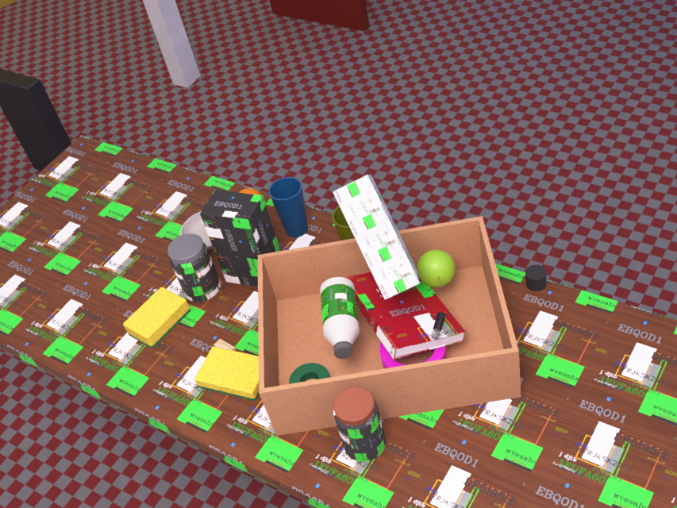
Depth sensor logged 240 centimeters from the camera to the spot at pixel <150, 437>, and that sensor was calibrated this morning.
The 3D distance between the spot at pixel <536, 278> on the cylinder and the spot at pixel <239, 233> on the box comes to 53 centimeters.
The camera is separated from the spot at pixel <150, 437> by 240 centimeters.
